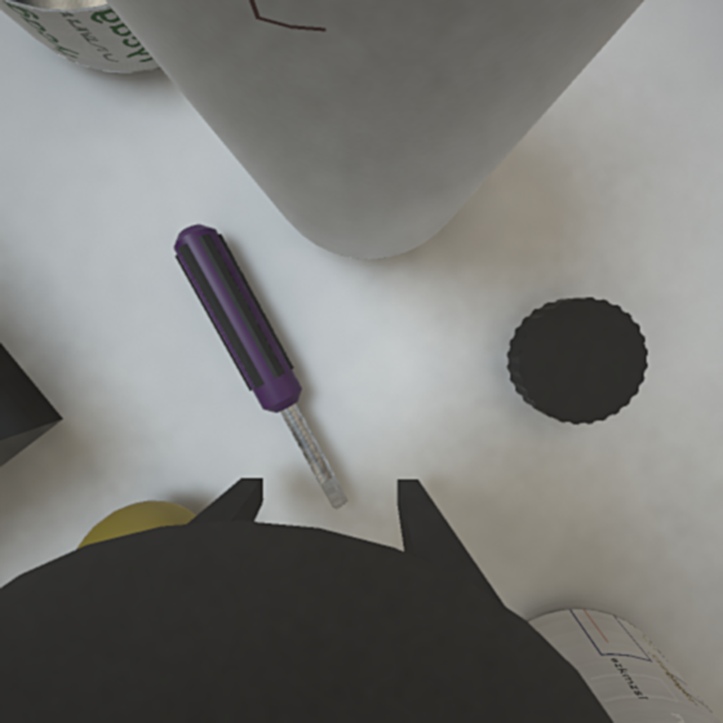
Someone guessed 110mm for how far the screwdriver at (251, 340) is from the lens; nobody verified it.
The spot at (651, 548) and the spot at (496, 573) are 55mm apart.
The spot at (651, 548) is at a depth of 148mm.
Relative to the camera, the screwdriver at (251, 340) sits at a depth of 127mm.
